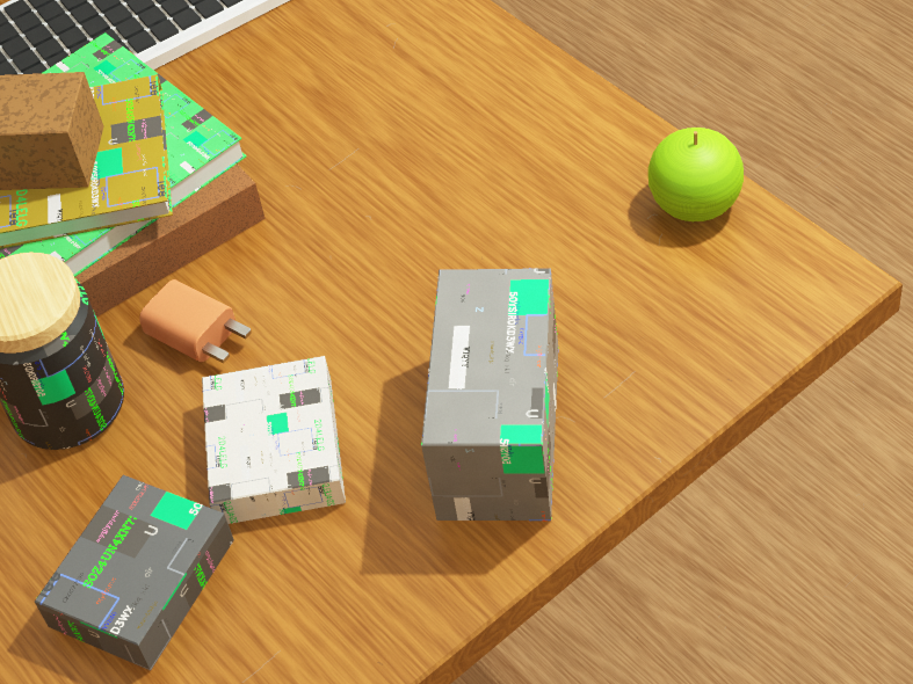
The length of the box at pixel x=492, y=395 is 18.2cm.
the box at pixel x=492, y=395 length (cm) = 18.2
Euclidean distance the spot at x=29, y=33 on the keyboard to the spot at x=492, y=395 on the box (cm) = 67
